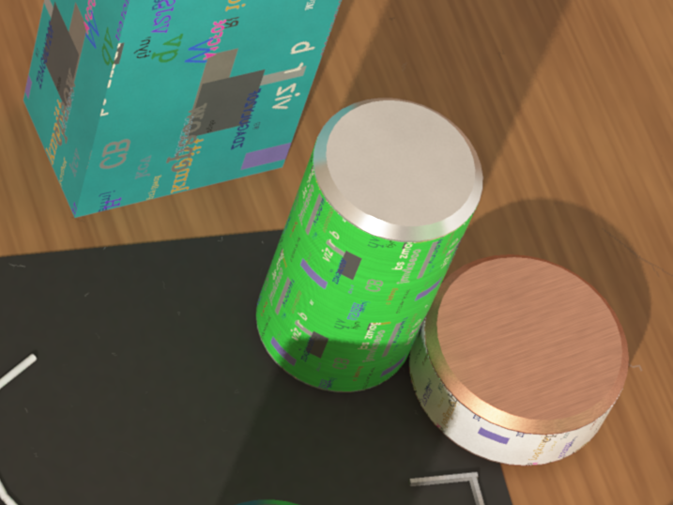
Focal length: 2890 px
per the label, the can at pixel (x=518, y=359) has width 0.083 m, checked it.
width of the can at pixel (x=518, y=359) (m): 0.083
